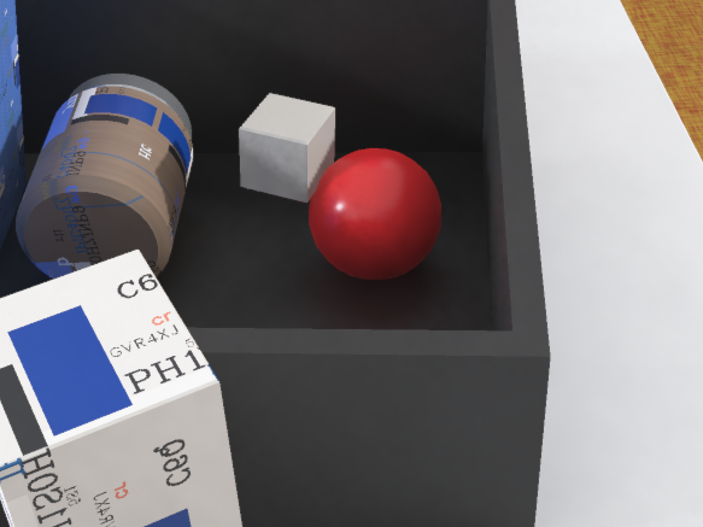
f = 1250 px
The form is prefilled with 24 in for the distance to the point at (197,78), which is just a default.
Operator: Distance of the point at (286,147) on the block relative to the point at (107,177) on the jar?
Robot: 3.7 in.
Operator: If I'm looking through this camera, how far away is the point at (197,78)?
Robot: 29.4 in.
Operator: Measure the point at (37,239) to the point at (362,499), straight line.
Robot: 9.2 in.
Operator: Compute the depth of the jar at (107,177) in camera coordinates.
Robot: 25 in.
